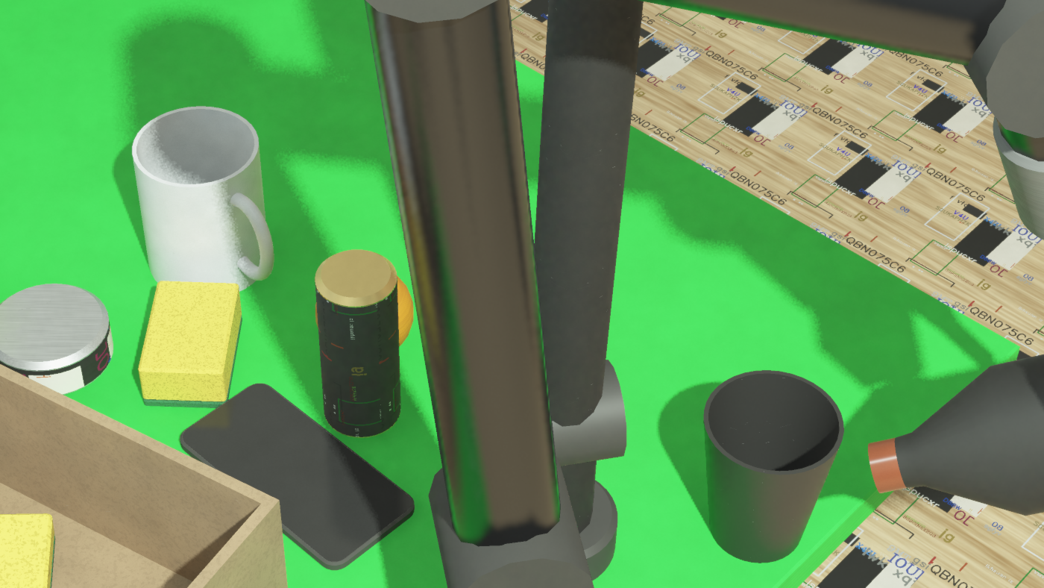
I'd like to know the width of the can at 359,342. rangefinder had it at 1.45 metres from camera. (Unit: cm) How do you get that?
Depth = 145.0 cm (as stated)
Opposite edges: (319, 345), (398, 342)
Span in pixels = √((398 − 319)² + (345 − 342)²) = 79 px
Focal length ≈ 1950 px
Physical span = depth × span in pixels / focal length = 145.0 × 79 / 1950 = 5.9 cm
